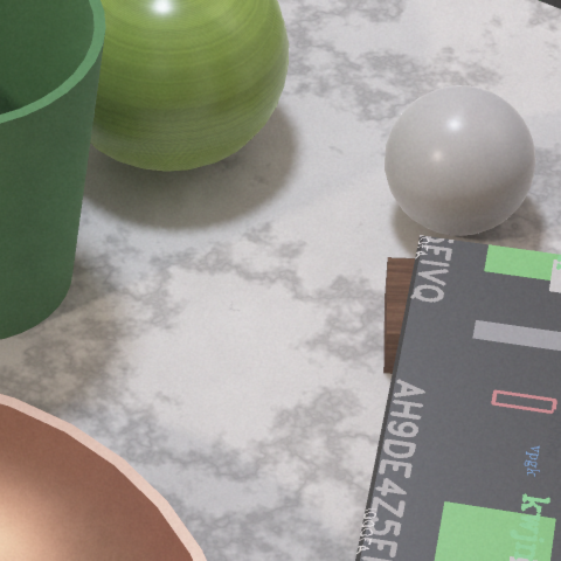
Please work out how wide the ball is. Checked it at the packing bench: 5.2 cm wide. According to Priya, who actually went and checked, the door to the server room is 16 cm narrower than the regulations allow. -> 5.2 cm
